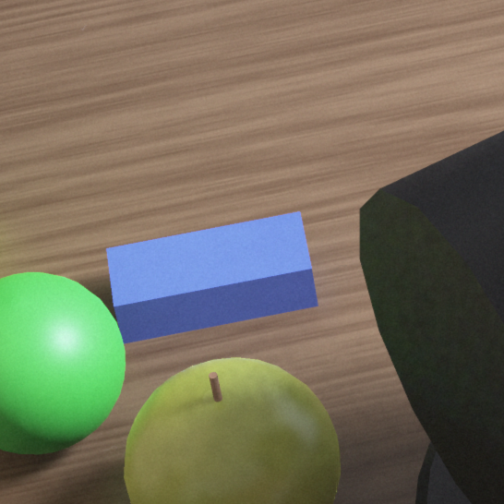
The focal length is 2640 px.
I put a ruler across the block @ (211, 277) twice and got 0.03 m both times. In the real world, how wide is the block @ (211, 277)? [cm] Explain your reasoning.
Actual span = 3.0 cm (as stated)
There's nothing to calculate: the width is 3.0 cm.
